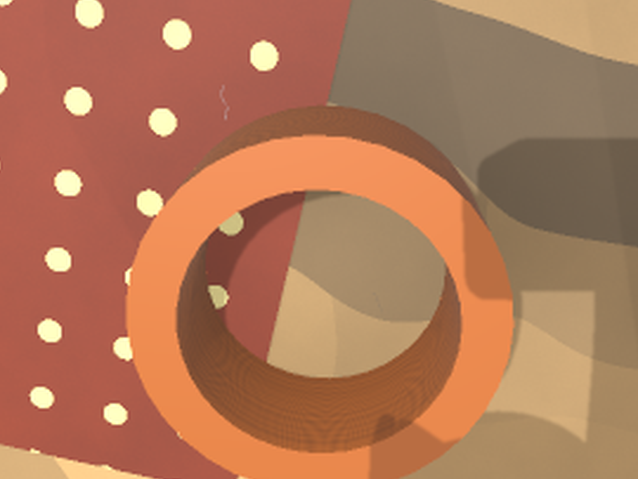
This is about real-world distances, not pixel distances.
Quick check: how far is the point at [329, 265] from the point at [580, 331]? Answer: 8.4 cm
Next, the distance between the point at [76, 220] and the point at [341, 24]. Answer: 10.1 cm
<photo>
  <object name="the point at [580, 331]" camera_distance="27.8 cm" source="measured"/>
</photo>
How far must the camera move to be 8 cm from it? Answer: 19.8 cm
